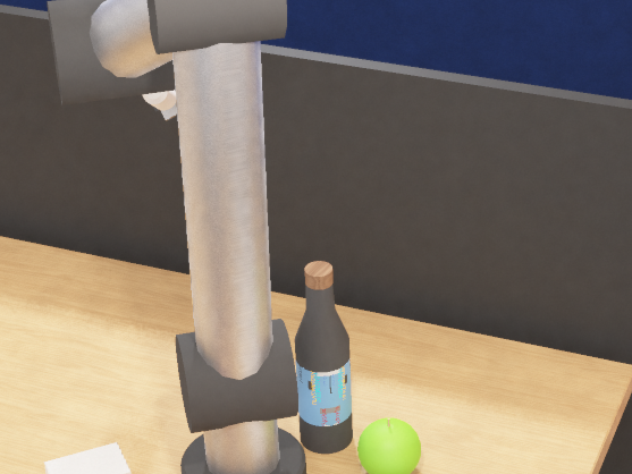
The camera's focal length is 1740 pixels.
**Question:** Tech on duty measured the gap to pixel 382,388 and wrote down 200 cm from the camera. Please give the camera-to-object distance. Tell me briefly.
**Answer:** 200 cm.

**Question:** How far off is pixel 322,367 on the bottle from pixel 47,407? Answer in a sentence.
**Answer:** I get 35 cm.

